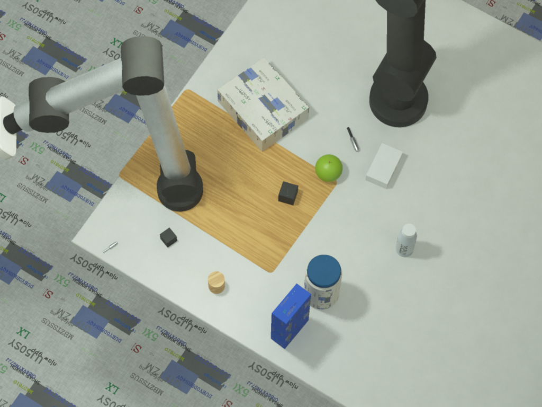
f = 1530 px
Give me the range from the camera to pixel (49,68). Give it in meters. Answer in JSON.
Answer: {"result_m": 4.75}
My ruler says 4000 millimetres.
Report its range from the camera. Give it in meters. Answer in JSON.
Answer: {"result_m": 4}
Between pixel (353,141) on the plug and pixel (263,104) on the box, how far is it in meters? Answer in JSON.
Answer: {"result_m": 0.2}
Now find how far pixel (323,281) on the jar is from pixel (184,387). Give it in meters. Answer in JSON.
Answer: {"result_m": 0.94}
